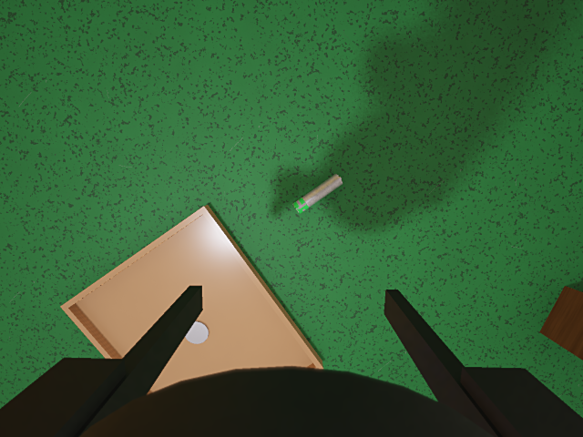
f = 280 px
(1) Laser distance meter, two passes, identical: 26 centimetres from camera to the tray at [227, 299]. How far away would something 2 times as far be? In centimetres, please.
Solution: 52
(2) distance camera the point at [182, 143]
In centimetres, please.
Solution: 24
